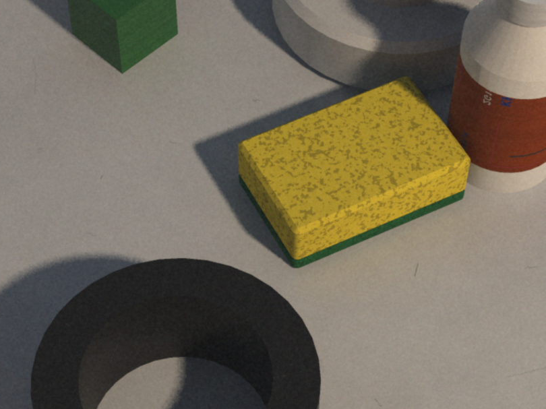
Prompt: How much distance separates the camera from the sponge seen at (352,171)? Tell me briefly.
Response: 0.652 meters, roughly.

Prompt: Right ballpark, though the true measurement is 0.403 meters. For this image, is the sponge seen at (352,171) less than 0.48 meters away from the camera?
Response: Yep.

